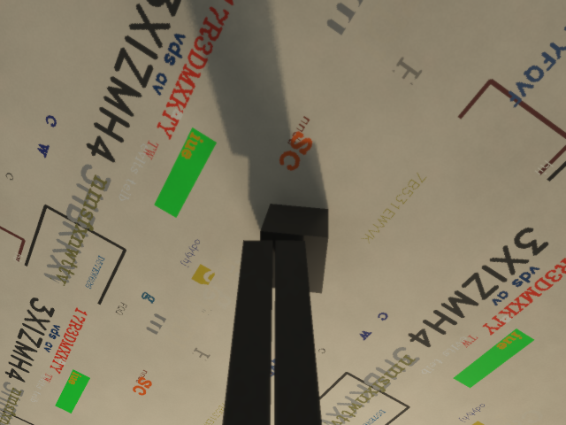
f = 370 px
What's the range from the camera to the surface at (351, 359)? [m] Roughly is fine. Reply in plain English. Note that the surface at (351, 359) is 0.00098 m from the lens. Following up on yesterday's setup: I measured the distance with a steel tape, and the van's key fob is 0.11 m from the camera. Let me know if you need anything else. Roughly 0.19 m. The 0.00098 m figure must have the wrong number or unit.
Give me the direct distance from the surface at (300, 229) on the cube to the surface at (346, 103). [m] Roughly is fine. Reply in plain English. approx 0.05 m
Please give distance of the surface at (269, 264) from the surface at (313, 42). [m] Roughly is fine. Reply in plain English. ~0.08 m
